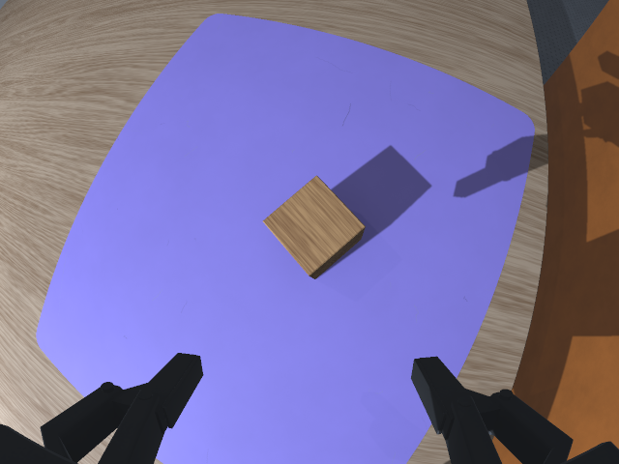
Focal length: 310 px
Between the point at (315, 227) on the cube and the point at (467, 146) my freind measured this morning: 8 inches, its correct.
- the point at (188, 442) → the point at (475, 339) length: 13 inches
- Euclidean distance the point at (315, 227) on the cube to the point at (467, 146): 8 inches
